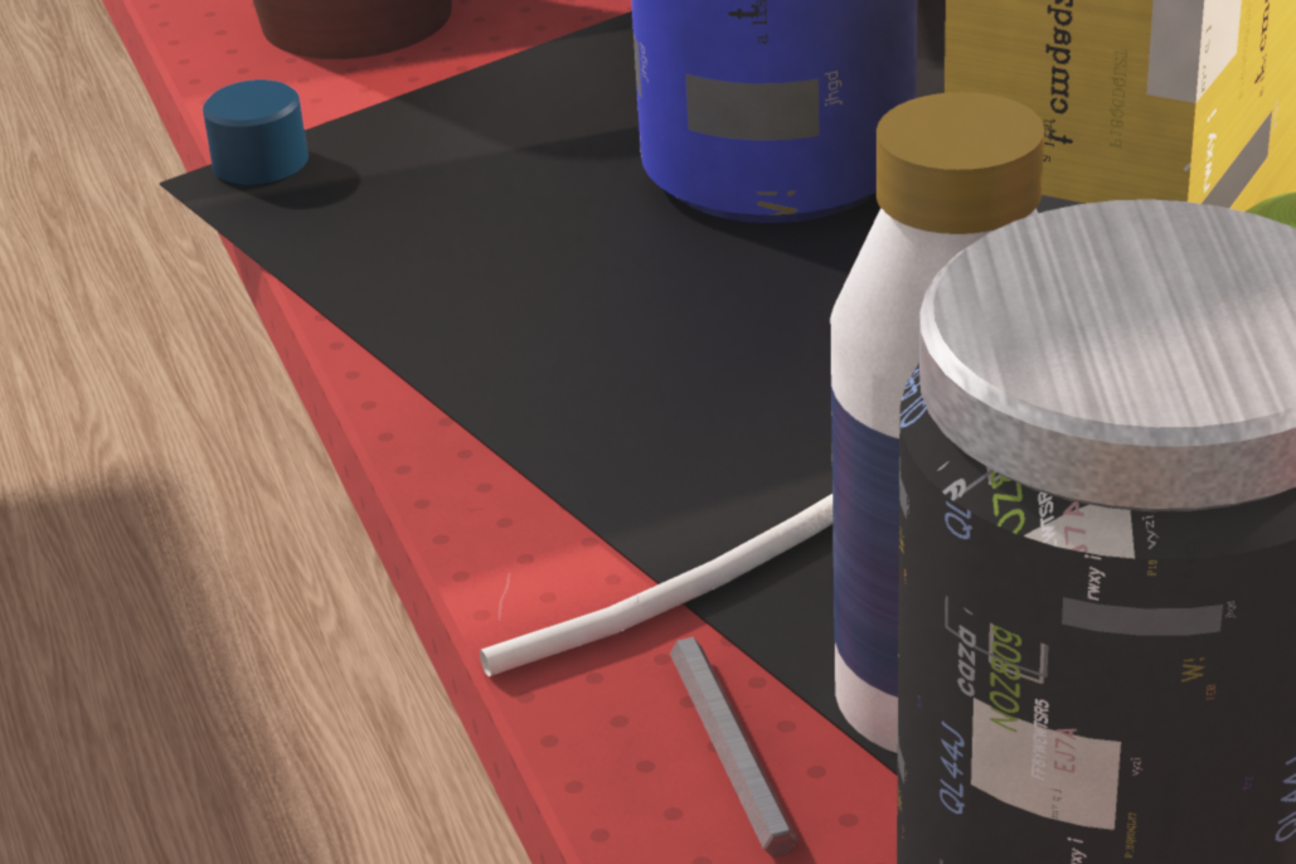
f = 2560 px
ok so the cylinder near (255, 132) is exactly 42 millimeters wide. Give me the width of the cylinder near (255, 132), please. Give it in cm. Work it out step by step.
Actual size = 4.2 cm (given)
So the width is 4.2 cm.
